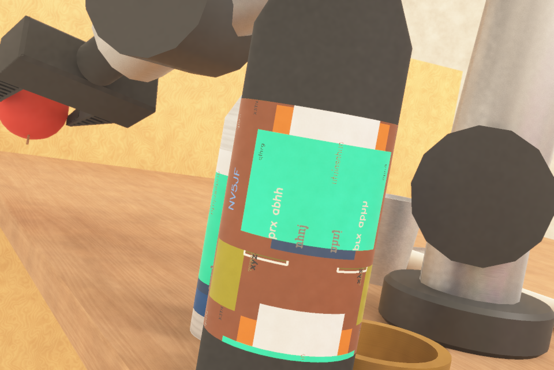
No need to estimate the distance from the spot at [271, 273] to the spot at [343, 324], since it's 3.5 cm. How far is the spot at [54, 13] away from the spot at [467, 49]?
184.2 cm
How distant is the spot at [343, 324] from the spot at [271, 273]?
3.5 cm
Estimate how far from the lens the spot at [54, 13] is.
118.6 cm
